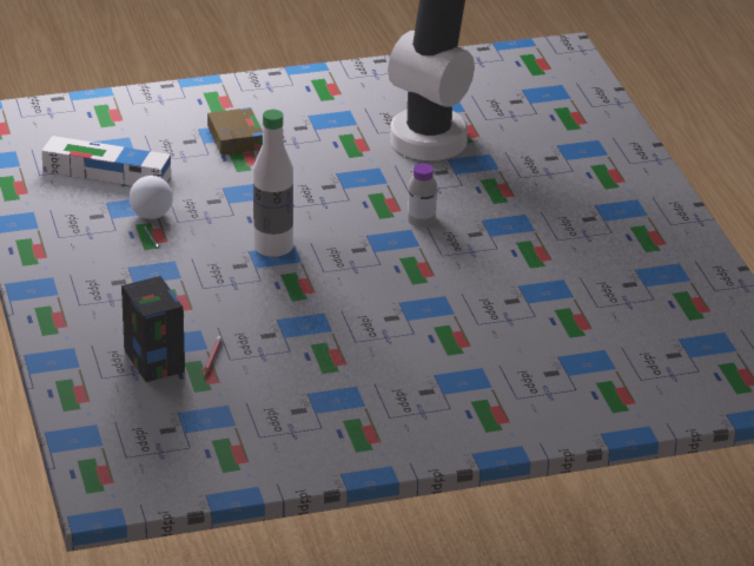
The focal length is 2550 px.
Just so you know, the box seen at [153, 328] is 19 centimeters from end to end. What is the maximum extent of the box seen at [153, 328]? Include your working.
True size ≈ 19.0 cm (from the question)
No estimate is needed, so the answer is 19.0 cm.
